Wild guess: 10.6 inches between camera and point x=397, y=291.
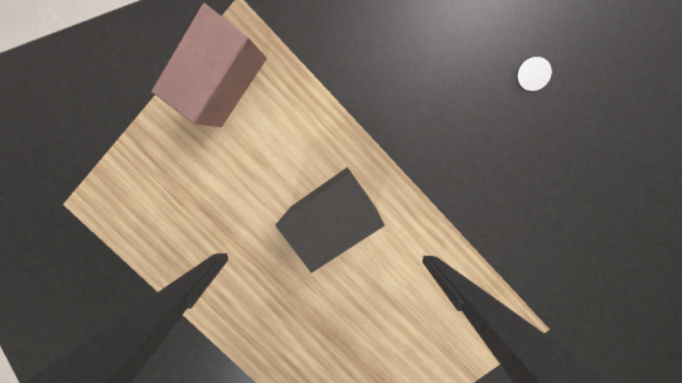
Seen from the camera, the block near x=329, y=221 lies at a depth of 6.2 inches.
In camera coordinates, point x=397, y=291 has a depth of 8.5 inches.
